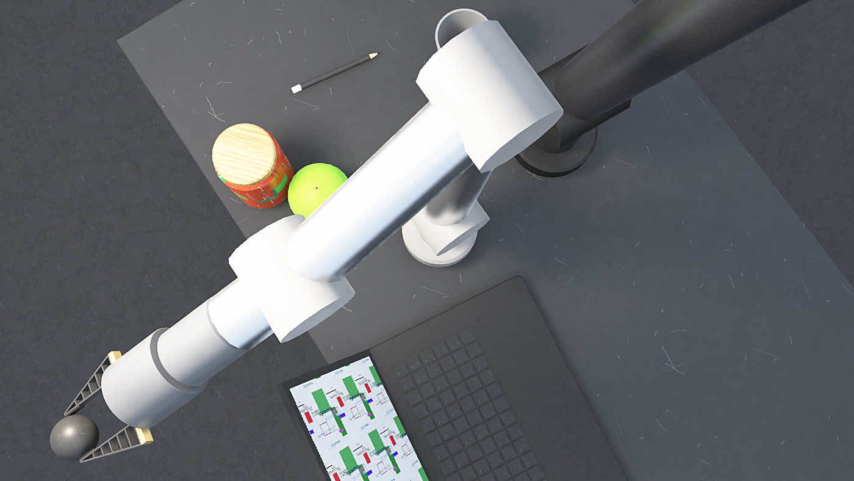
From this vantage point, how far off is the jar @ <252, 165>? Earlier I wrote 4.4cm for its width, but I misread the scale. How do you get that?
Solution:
True size ~ 7.9 cm
Endpoints: (230, 189), (277, 142)
Size in the image = sqrt((277 - 230)**2 + (189 - 142)**2) = 66 px
Focal length ~ 770 px
Depth = focal length * true size / size in the image = 770 * 7.9 / 66 = 92.2 cm
